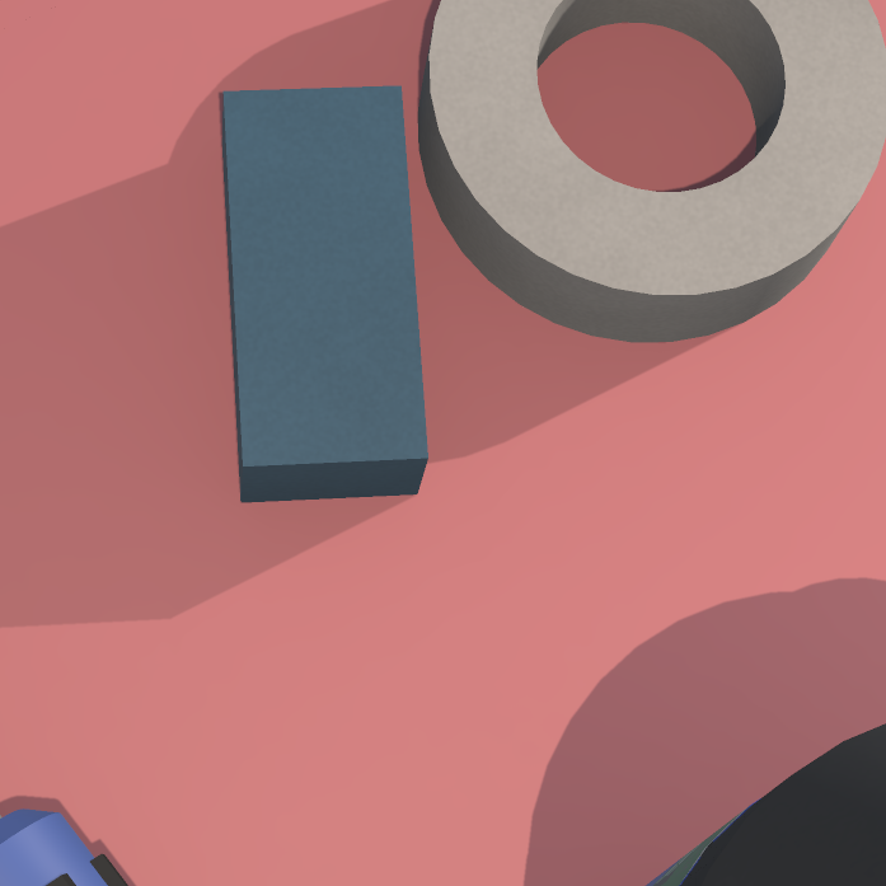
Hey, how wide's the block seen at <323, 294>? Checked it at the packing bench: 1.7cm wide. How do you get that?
Actual span: about 1.7 cm (given)
So the width is 1.7 cm.
